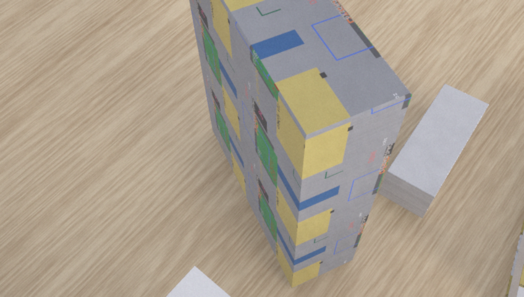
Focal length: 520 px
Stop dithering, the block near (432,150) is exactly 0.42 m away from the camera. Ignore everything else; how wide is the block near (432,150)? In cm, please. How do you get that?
Distance = 42.0 cm, as given
Endpoints: (411, 135), (455, 161)
Size in pixels = √((455 − 411)² + (161 − 135)²) = 51 px
Physical size = distance × size in pixels / focal length = 42.0 × 51 / 520 = 4.1 cm
